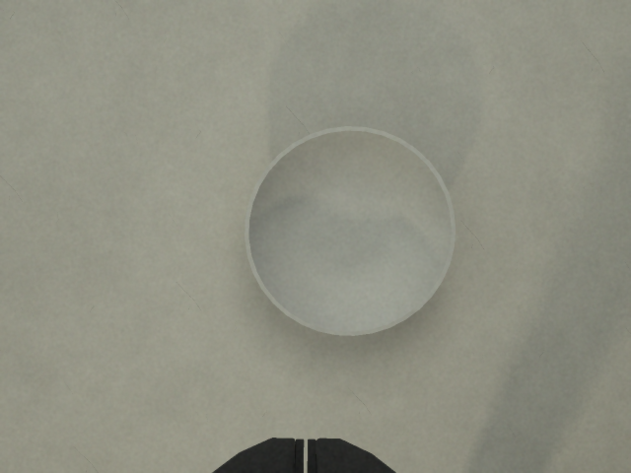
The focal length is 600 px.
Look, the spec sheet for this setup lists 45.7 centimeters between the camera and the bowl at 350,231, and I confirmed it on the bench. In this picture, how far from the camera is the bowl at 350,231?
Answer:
45.7 centimeters
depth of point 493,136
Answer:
45.4 centimeters
